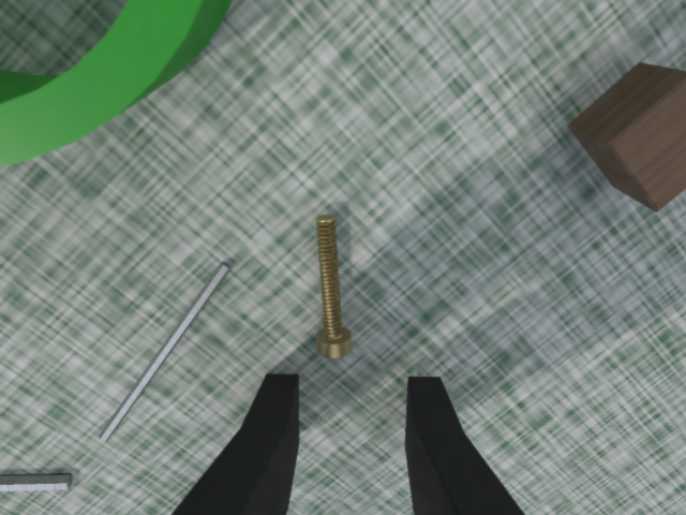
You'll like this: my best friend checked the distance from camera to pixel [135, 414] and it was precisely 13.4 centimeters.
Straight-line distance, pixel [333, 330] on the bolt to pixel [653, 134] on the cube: 6.9 centimeters.
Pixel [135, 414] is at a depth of 13.4 centimeters.
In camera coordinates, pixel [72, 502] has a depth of 14.2 centimeters.
